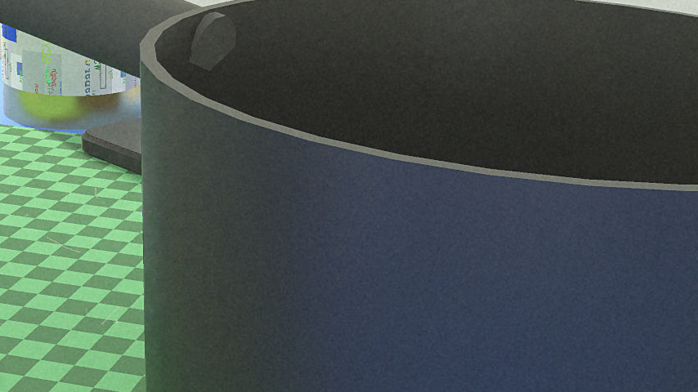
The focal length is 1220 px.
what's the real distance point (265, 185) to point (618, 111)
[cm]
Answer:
16.5 centimetres.
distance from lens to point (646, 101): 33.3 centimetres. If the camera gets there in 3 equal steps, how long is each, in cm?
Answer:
11.1 centimetres.
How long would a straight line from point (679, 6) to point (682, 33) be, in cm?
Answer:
429.8 centimetres.
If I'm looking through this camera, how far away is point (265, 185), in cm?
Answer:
20 centimetres.
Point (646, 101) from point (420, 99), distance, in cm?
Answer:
6.2 centimetres.
